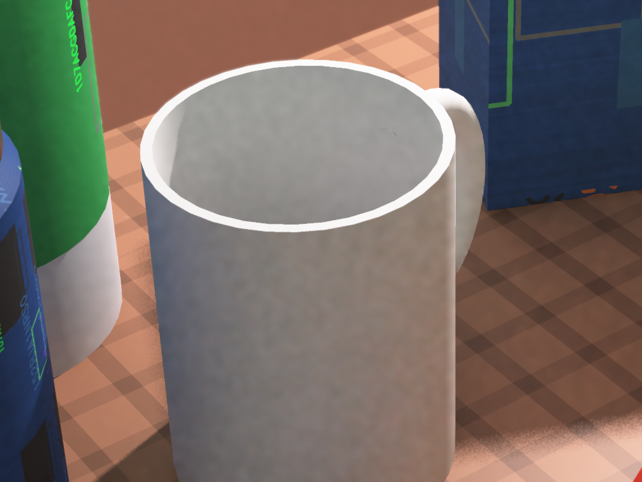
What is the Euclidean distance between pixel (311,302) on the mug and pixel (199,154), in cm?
7
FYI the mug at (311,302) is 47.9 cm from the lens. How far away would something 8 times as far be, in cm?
383.2
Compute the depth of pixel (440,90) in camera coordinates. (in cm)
54.1
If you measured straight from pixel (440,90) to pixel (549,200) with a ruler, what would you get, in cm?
11.6
